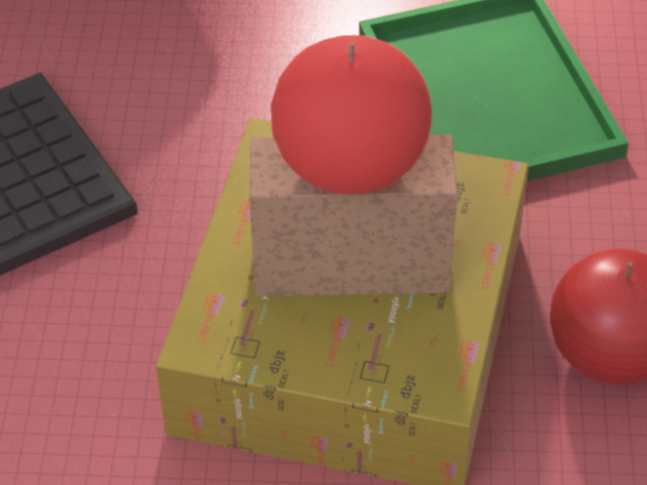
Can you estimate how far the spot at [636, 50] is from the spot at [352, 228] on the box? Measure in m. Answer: Approx. 0.333 m.
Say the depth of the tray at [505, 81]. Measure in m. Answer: Approx. 1.056 m.
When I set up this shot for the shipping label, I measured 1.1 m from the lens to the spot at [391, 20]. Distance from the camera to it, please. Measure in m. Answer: 1.1 m.
